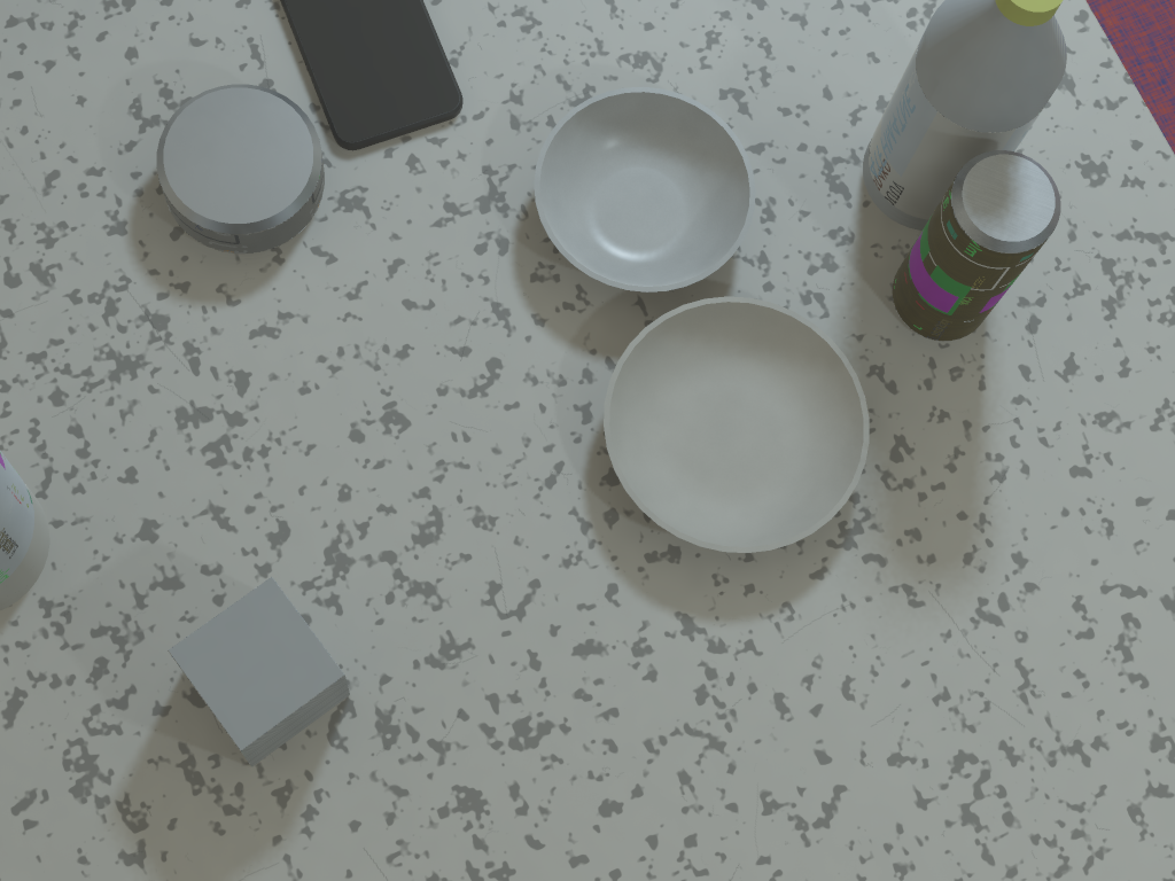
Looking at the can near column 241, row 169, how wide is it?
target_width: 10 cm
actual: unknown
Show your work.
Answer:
Depth: about 100.8 cm
Edge pixels: (160, 182), (321, 155)
Span in the image = sqrt((321 - 160)^2 + (182 - 155)^2) = 163 px
Focal length: about 1950 px
True span = depth * span in the image / focal length = 100.8 * 163 / 1950 = 8.4 cm
